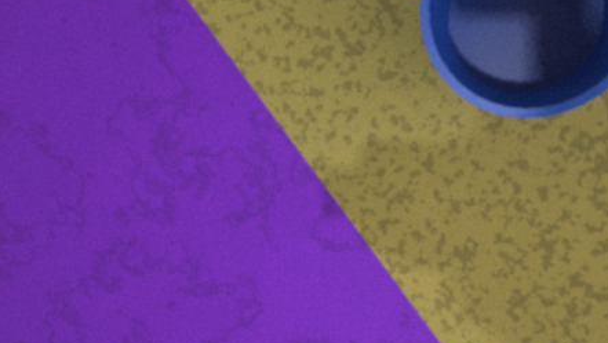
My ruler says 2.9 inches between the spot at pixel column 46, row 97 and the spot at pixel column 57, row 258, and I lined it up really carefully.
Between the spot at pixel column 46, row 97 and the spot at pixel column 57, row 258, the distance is 2.9 inches.
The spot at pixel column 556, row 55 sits 7.2 inches from the camera.
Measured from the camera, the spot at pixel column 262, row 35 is 8.5 inches away.
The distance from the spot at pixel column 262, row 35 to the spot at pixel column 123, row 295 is 5.3 inches.
